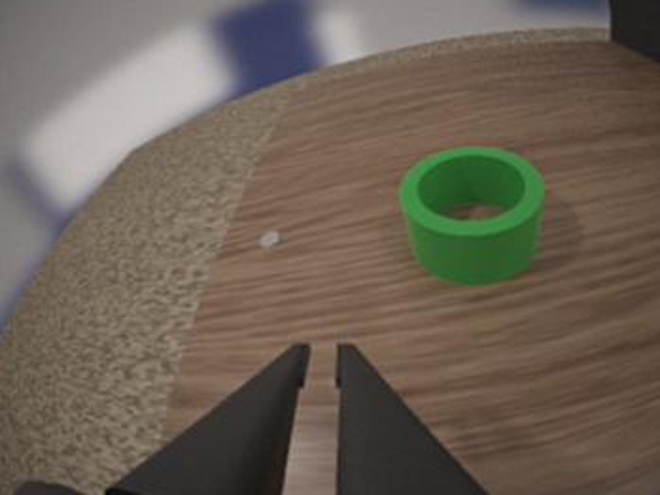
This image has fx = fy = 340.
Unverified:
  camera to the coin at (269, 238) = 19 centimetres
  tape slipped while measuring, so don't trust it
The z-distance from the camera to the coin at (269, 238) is 32.2 centimetres.
